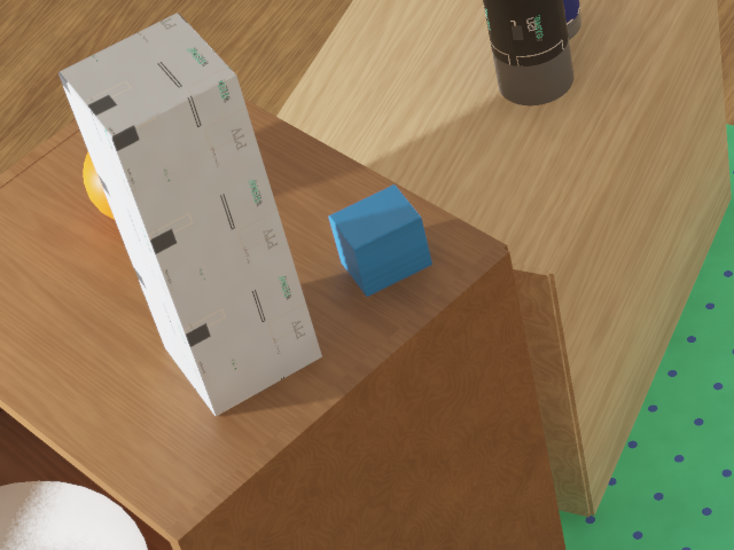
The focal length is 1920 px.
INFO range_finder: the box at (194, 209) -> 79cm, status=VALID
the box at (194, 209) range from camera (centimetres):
79
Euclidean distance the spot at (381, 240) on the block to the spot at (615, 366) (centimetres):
39
